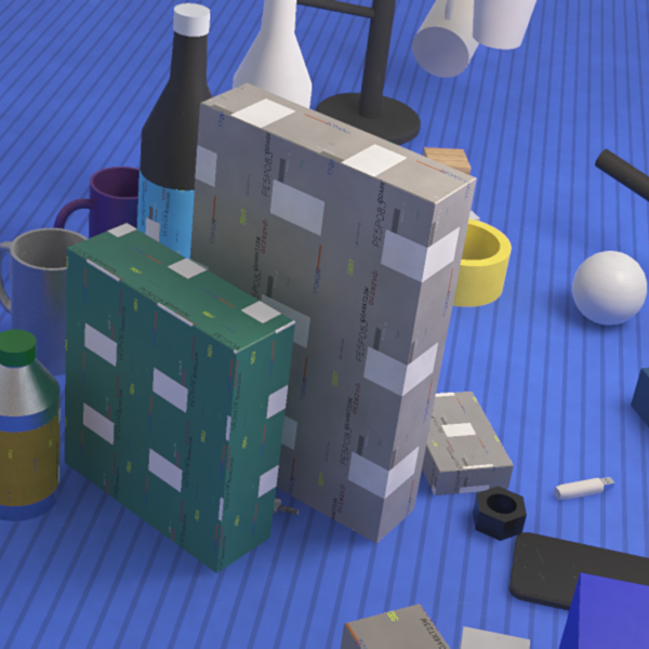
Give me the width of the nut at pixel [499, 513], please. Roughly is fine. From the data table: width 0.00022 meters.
About 0.04 meters, going by the photo. Is 0.00022 meters a typo?

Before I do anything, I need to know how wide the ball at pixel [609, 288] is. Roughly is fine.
0.07 meters

